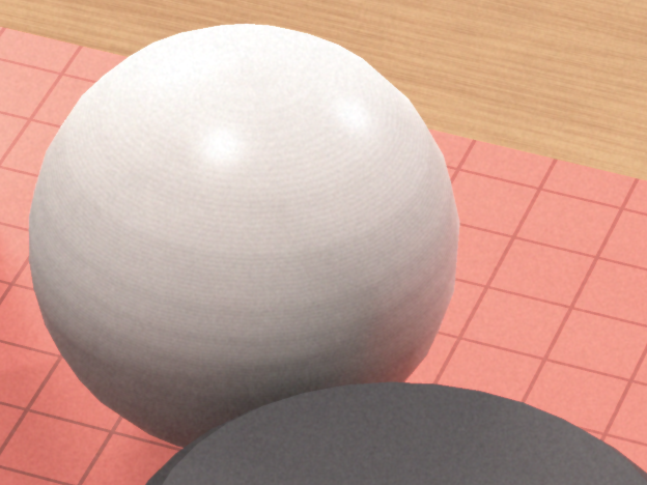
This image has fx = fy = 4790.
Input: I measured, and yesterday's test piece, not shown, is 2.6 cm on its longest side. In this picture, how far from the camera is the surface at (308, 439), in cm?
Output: approx. 70 cm
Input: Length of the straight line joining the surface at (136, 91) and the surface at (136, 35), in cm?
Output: approx. 147.5 cm
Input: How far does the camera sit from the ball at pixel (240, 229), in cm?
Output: approx. 70.7 cm
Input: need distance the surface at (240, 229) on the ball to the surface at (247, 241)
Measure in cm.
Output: approx. 0.2 cm
